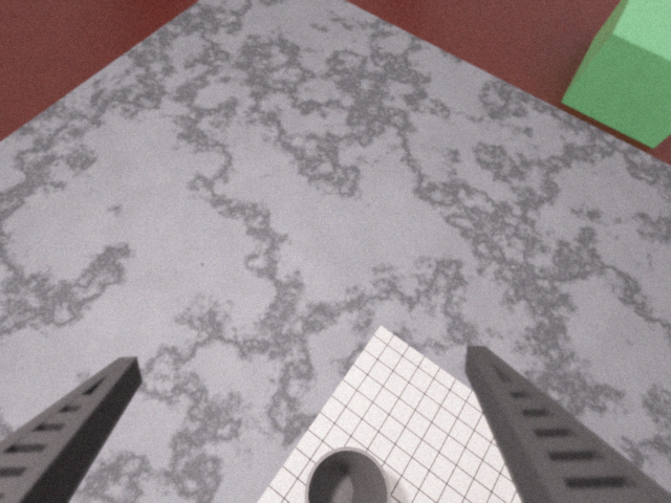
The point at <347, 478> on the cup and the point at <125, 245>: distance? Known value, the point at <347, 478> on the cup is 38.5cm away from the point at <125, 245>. 38.5cm
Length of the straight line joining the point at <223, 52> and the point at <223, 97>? 10.3cm
